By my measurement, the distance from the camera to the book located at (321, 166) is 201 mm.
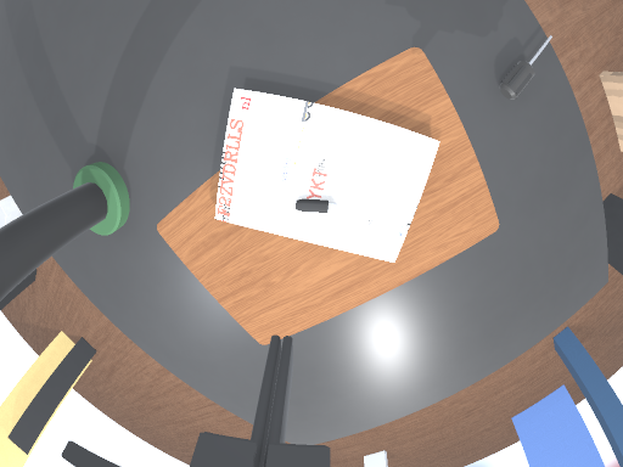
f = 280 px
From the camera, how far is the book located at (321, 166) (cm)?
20.1 centimetres

